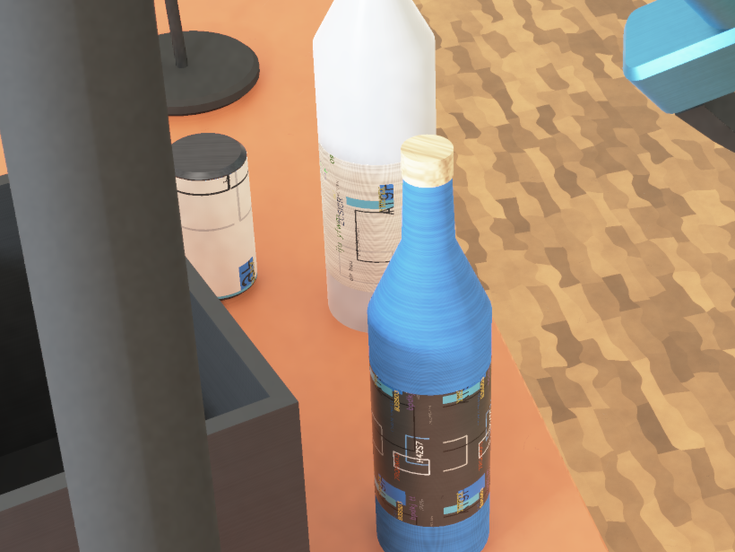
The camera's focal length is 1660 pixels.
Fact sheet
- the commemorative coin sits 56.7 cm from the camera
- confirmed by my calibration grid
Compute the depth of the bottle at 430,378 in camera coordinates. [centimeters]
99.2 cm from the camera.
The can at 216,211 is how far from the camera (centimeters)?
Around 128 cm.
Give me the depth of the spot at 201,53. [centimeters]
Maybe 163.1 cm.
